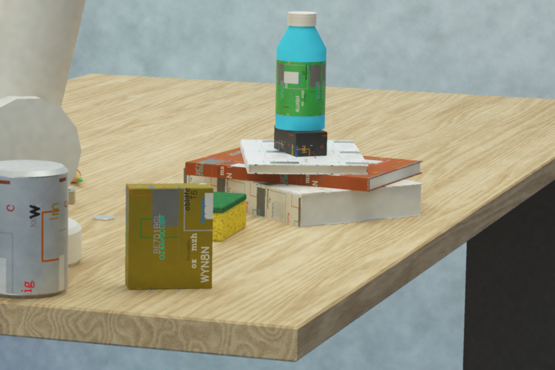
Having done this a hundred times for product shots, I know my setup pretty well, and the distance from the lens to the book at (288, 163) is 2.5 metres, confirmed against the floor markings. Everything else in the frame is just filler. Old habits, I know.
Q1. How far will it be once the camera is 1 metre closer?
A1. 1.5 metres

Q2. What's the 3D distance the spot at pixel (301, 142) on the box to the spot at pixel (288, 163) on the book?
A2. 0.05 metres

